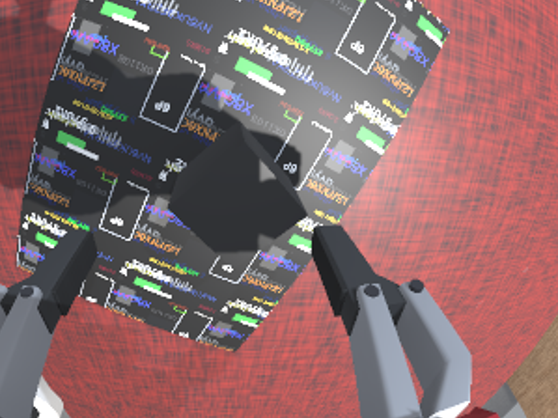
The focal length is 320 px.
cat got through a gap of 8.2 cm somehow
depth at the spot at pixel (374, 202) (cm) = 16.9
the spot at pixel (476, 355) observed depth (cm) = 28.8
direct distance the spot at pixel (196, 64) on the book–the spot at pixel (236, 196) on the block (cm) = 5.7
